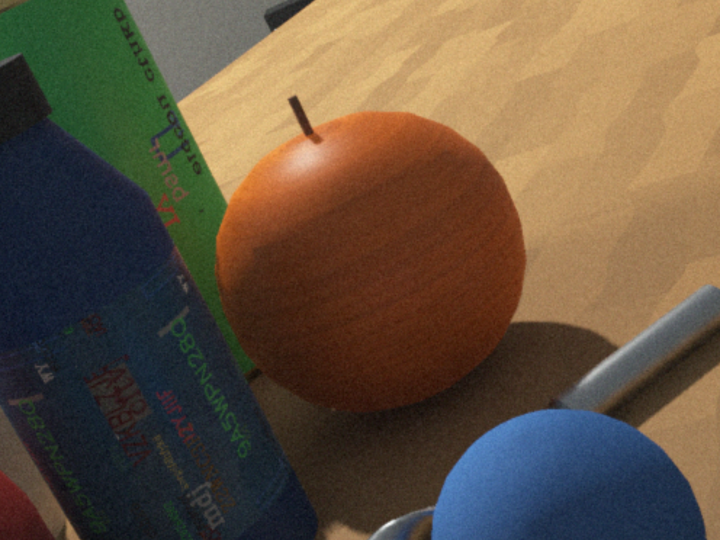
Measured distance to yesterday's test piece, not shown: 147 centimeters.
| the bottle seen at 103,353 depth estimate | 25 centimeters. |
